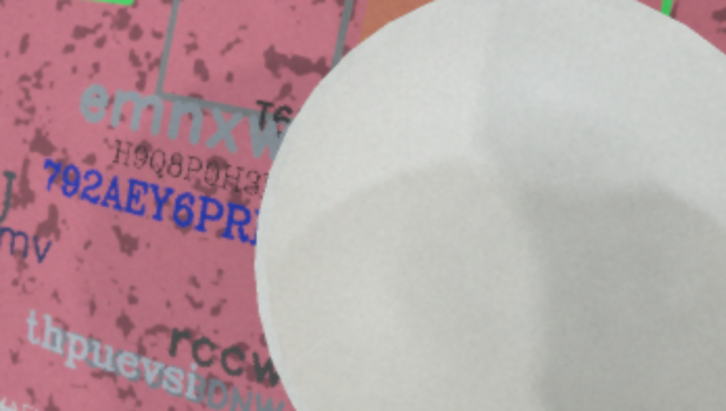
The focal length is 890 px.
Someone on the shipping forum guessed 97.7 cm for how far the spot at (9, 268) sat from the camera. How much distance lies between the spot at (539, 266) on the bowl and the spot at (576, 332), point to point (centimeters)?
2
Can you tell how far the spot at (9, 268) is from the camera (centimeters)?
28.6
